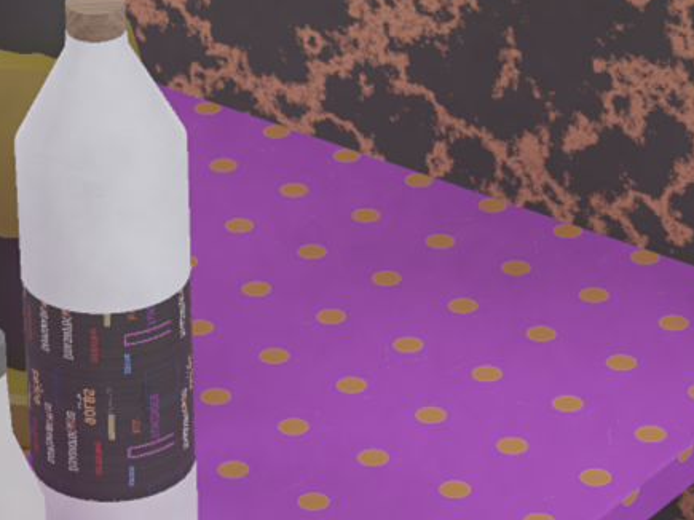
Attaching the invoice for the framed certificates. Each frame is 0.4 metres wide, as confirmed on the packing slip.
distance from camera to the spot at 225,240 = 2.5 metres
